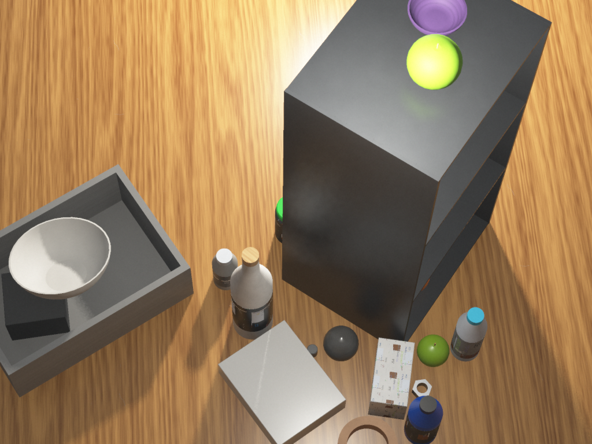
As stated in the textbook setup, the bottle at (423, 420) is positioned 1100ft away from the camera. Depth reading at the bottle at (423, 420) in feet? That 1100ft doesn't fit this picture. I'd estimate 8ft.
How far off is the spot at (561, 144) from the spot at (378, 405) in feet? Roughly 2ft.
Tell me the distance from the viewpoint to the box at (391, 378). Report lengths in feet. Roughly 8ft.
